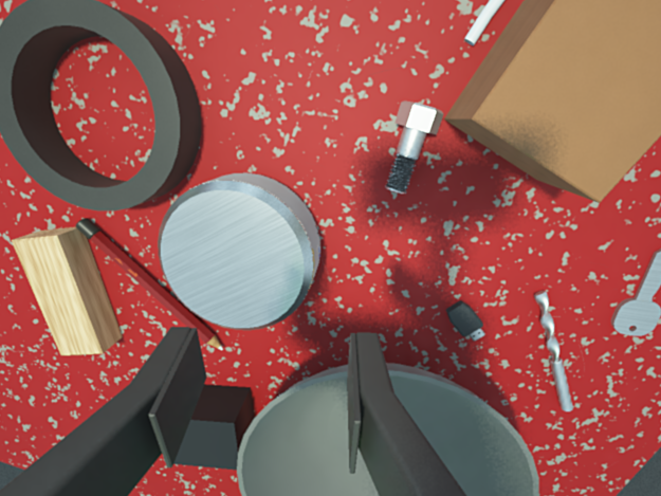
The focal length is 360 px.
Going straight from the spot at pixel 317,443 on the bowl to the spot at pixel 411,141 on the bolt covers 8.5in.
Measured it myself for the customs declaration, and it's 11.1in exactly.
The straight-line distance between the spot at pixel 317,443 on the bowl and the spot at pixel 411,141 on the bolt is 11.1in.
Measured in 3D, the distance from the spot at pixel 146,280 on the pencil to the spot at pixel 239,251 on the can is 4.4in.
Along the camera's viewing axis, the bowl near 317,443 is 13.4in out.
